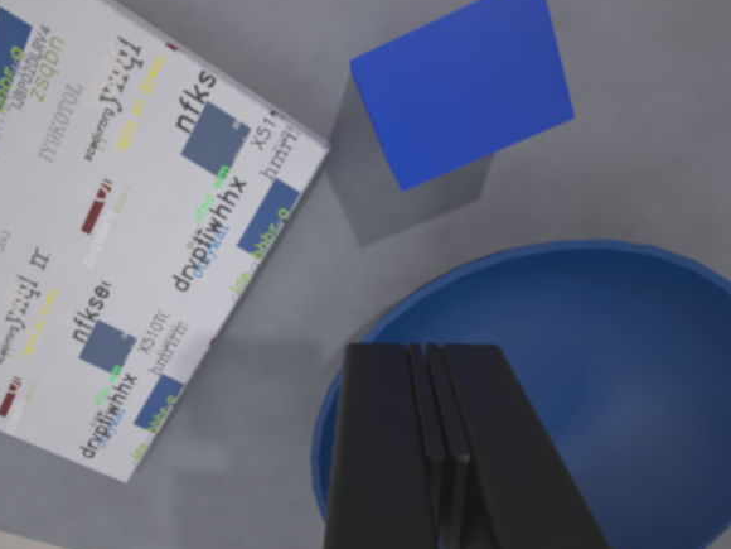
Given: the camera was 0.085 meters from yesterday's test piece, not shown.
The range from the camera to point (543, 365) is 0.209 meters.
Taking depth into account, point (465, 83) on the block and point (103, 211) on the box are 0.13 meters apart.
